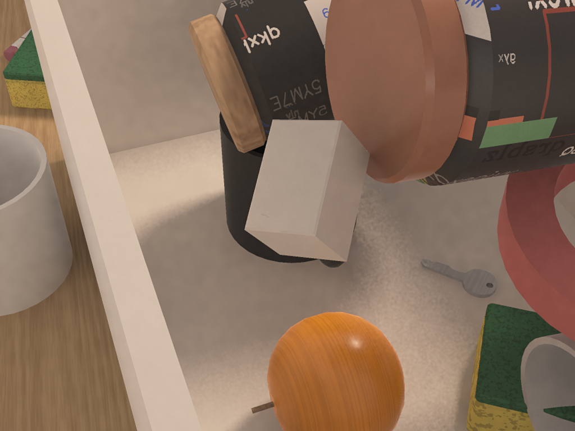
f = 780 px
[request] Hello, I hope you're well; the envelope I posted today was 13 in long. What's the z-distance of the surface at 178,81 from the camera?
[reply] 20.4 in
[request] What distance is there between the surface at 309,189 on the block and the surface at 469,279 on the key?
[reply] 9.1 in
